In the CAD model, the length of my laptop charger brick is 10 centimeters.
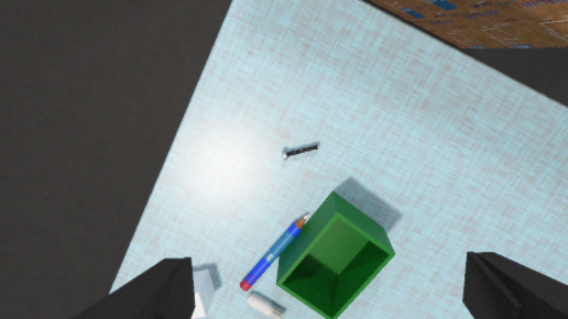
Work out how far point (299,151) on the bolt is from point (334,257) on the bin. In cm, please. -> Around 13.3 cm
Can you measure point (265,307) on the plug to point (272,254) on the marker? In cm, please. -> Around 6.8 cm
